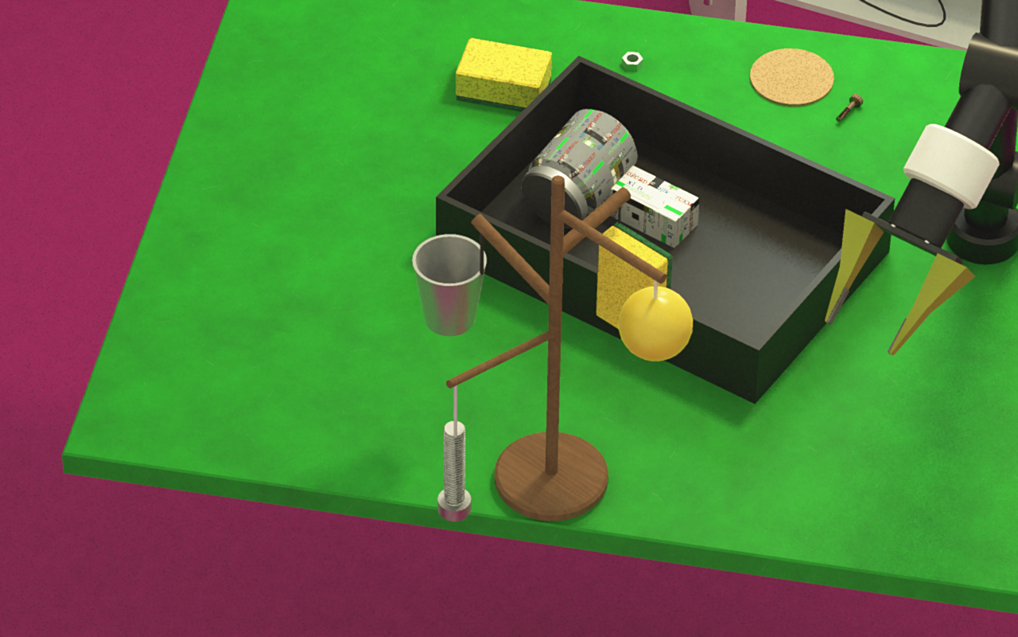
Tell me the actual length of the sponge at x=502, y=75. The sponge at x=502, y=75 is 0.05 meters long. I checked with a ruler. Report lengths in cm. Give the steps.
Physical size ≈ 5.0 cm, as given
Answer: 5.0 cm
